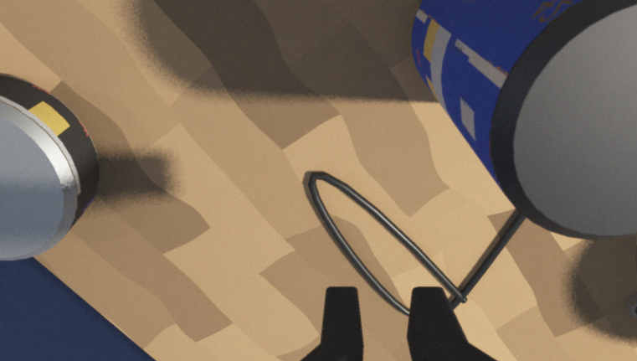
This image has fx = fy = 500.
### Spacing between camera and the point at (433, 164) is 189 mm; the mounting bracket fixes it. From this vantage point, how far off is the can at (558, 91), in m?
approximately 0.083 metres

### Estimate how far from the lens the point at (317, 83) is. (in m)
approximately 0.175 metres

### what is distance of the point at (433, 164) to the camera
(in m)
0.189 metres

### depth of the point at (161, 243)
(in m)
approximately 0.205 metres

